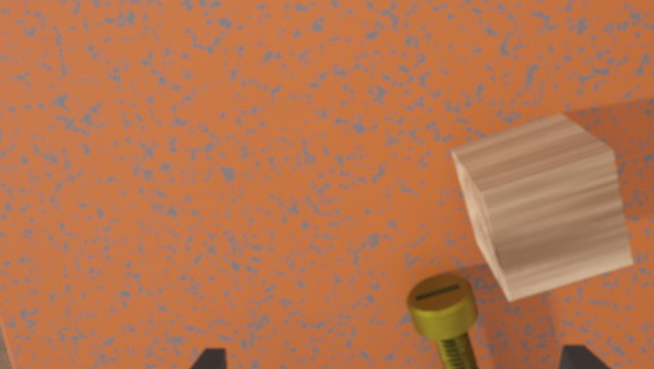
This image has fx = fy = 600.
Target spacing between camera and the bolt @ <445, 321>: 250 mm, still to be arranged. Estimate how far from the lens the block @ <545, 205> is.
163 mm
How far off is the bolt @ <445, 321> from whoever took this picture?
194 mm
